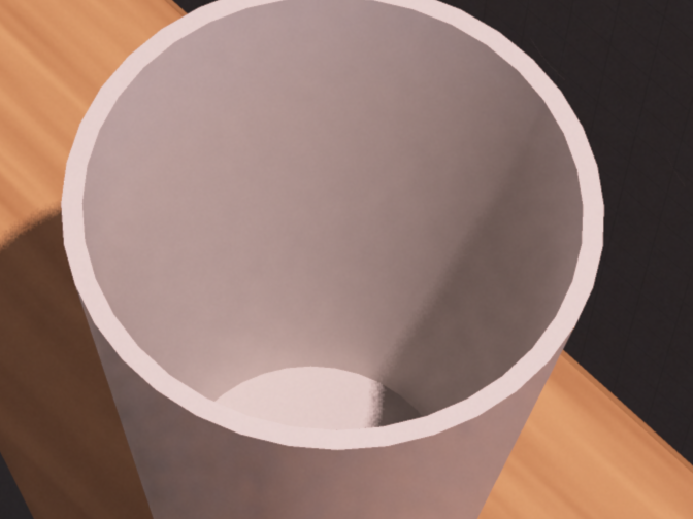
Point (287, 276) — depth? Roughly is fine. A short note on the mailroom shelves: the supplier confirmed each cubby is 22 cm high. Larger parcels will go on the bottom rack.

Point (287, 276) sits about 50 cm away.

